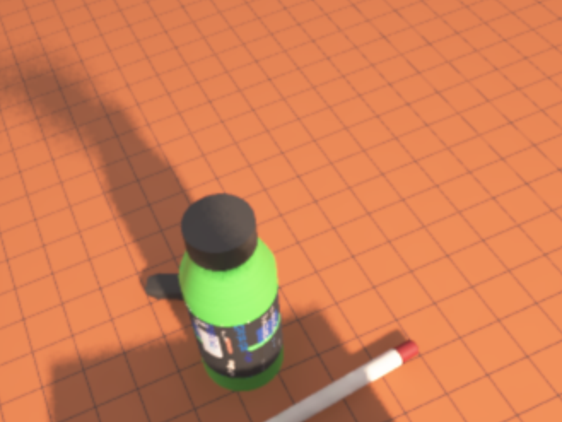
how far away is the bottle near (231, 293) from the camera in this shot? approximately 0.281 m
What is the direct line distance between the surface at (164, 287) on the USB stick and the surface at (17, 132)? approximately 0.183 m
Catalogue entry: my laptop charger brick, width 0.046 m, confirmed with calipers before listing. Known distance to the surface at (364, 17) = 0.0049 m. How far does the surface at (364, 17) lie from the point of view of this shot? Roughly 0.533 m. The 0.0049 m figure must have the wrong number or unit.
